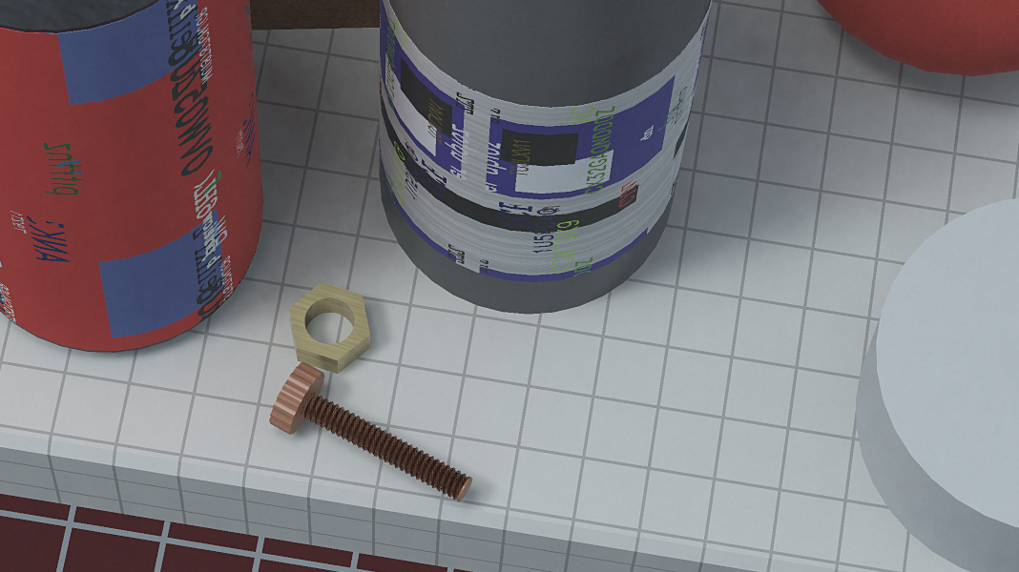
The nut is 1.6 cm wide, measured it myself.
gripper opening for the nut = 1.6 cm
